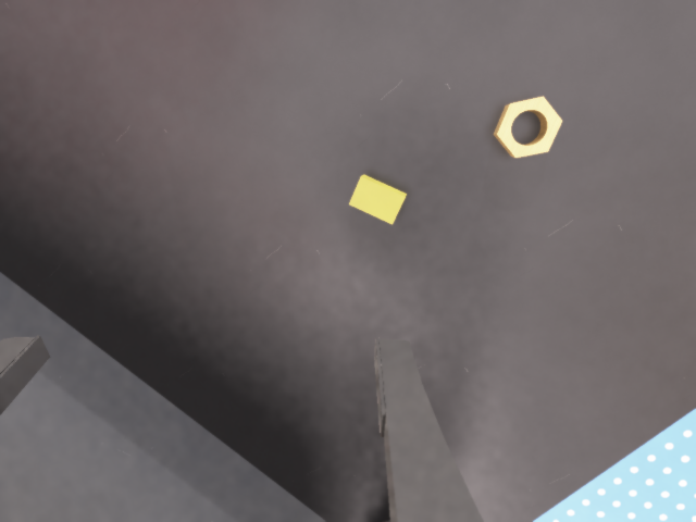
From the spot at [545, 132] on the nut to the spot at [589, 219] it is 8.2cm.
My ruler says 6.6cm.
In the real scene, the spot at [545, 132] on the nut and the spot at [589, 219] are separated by 6.6cm, point to point.
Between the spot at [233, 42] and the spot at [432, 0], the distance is 12.9cm.
